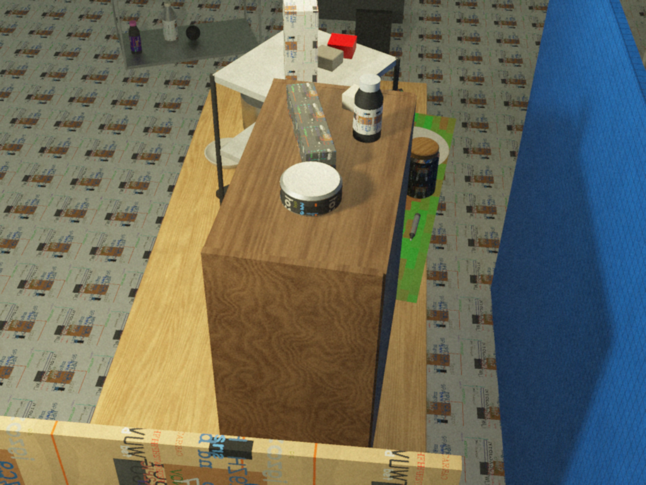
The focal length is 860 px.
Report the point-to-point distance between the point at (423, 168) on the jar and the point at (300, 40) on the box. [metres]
0.49 m.
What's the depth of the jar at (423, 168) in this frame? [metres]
1.87 m.
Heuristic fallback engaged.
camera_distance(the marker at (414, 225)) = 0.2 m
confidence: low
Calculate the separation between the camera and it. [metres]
1.84 m.
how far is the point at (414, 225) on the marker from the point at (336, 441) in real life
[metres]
0.65 m.
